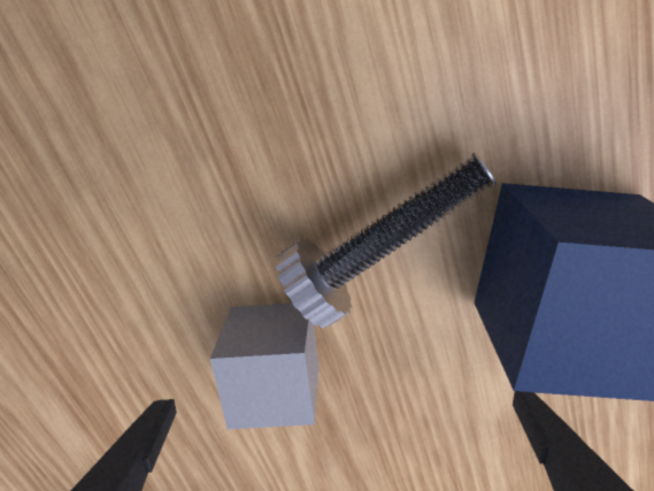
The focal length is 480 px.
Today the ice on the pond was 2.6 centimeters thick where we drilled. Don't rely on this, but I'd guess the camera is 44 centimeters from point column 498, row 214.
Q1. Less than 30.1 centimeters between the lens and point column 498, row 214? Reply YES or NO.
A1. YES

